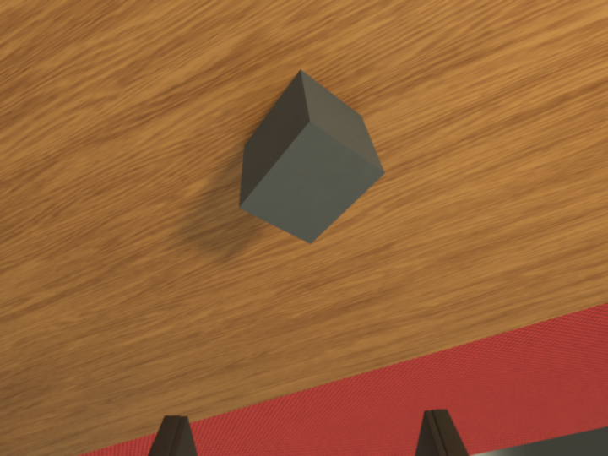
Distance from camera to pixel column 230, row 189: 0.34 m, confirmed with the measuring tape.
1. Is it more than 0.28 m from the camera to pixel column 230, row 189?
yes
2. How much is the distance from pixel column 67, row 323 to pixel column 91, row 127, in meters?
about 0.28 m
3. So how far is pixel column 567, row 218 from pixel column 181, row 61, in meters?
about 0.4 m
